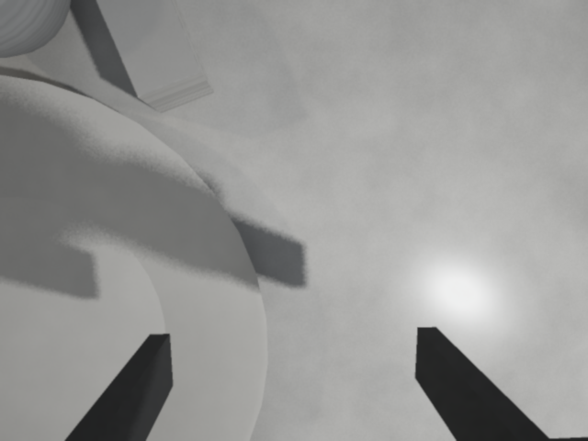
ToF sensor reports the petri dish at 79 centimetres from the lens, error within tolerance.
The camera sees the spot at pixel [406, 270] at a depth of 18 centimetres.
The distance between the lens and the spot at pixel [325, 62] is 16 centimetres.
